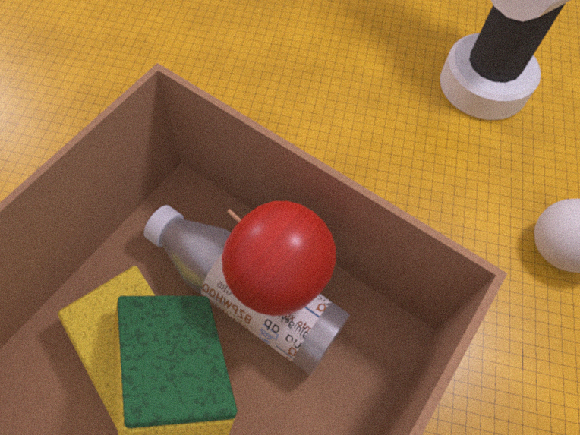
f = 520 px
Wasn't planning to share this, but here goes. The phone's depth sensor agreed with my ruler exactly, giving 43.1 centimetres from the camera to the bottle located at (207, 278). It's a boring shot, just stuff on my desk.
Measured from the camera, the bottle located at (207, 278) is 43.1 centimetres away.
